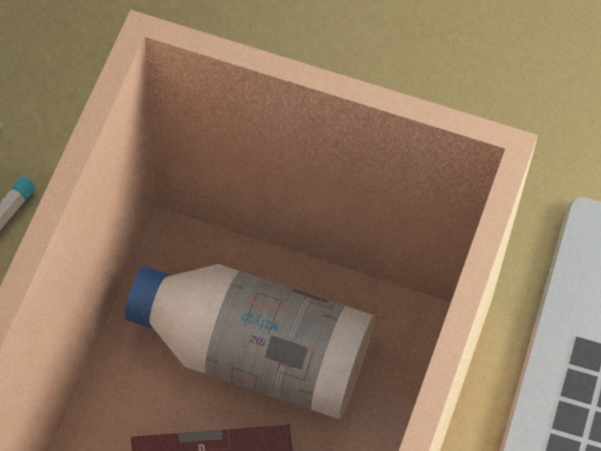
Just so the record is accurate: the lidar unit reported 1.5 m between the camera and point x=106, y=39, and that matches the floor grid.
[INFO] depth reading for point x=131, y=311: 1.334 m
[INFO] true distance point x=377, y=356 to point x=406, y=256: 0.075 m
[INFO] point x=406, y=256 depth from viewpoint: 1.361 m
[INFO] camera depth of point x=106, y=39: 1.5 m
